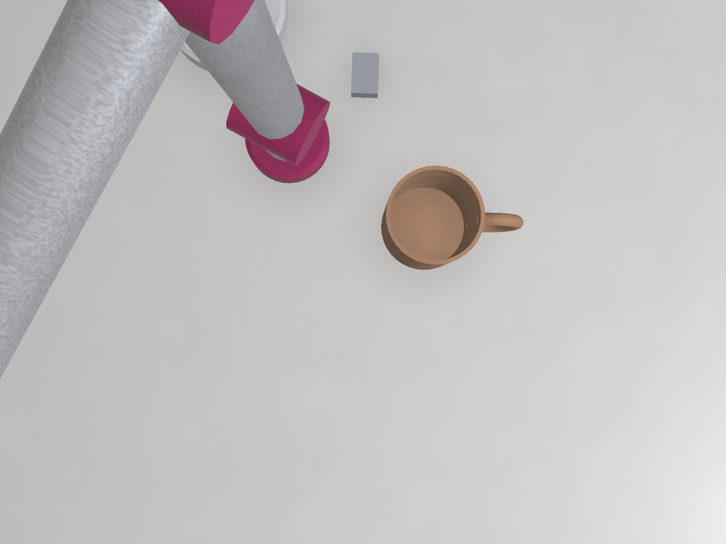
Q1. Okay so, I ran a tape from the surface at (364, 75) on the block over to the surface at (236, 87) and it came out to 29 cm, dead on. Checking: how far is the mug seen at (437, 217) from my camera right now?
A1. 71.8 cm

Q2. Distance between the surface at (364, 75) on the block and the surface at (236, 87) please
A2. 29 cm

